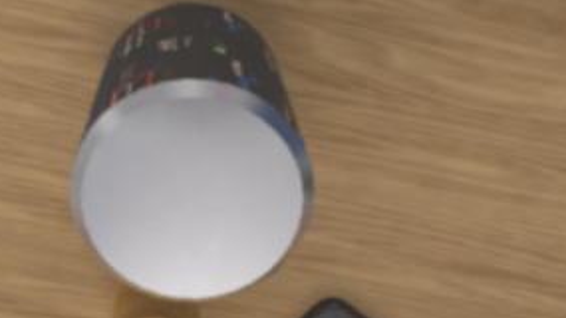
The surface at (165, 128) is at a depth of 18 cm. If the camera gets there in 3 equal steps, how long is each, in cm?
6 cm.
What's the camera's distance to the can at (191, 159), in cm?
18.4 cm.
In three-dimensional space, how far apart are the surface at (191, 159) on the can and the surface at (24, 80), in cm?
9.8 cm.
